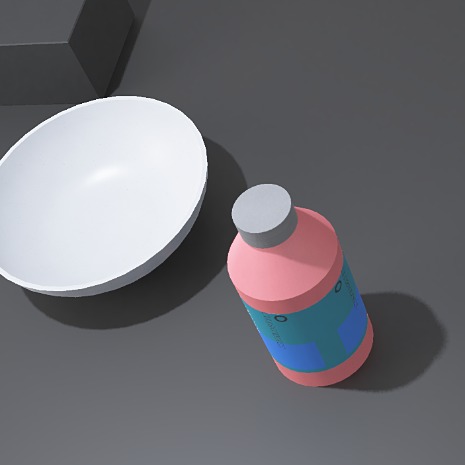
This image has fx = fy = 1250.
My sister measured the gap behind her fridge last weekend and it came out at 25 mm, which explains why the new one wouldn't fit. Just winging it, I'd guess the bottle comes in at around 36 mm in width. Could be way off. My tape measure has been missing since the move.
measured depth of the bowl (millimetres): 814
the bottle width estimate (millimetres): 56
